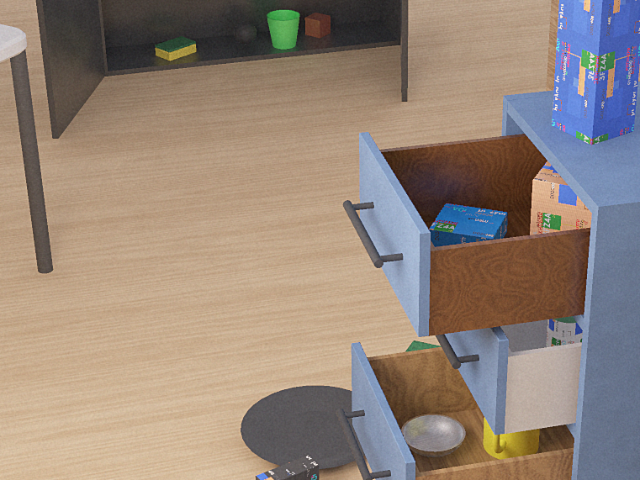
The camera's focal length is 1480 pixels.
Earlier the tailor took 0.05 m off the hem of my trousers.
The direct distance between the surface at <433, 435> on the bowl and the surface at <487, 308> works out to 0.38 m.
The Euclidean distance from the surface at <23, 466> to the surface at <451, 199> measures 0.81 m.
